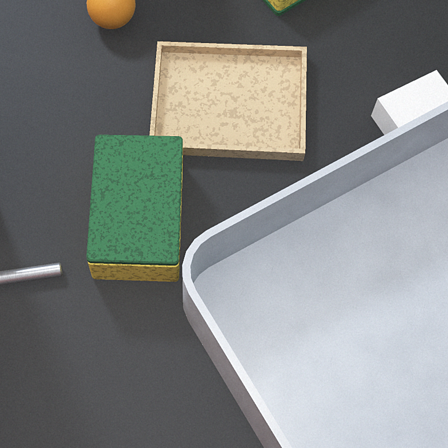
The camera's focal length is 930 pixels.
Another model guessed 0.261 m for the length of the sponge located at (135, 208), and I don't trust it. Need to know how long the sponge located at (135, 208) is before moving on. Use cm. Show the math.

Distance from the camera ≈ 65.6 cm
Endpoints: (132, 280), (137, 136)
Size in the image = √((137 - 132)² + (280 - 136)²) = 144 px
Physical size = distance from the camera × size in the image / focal length = 65.6 × 144 / 930 = 10.2 cm
